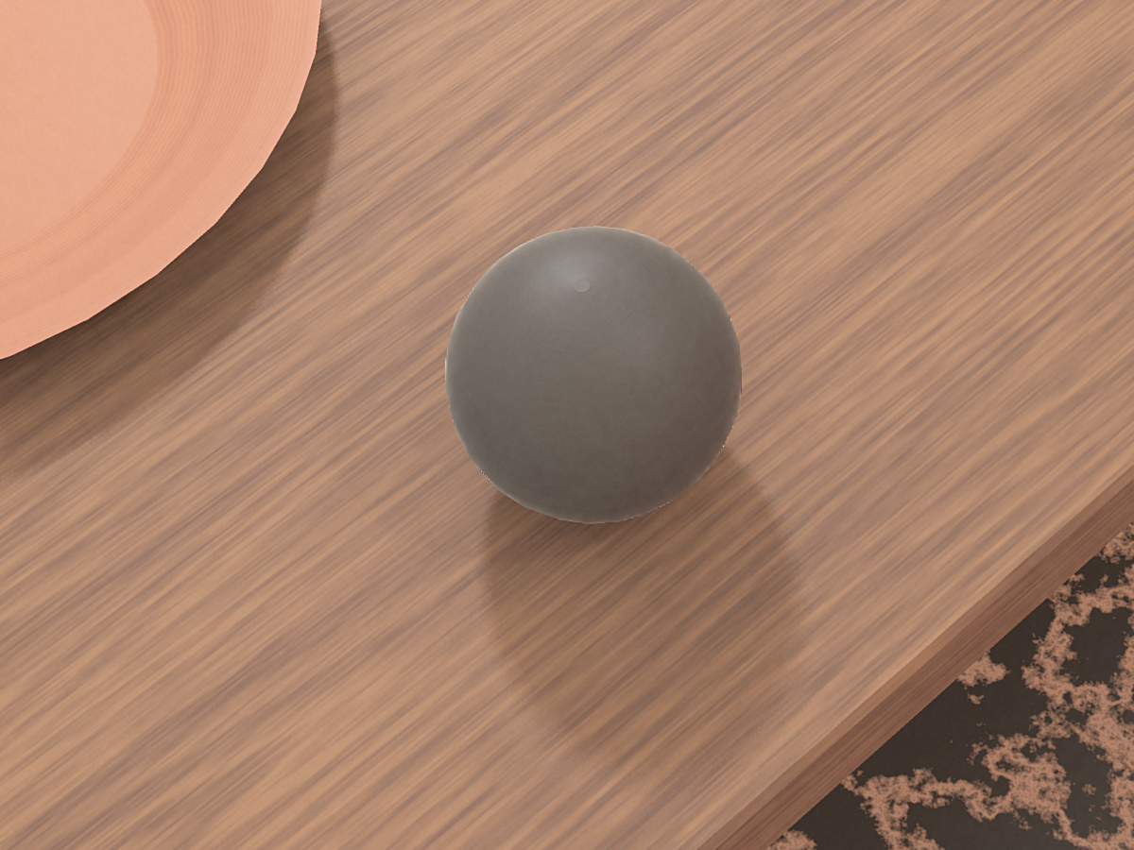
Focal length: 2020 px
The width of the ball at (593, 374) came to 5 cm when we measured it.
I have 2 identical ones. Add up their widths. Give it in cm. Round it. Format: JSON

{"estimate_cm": 10}

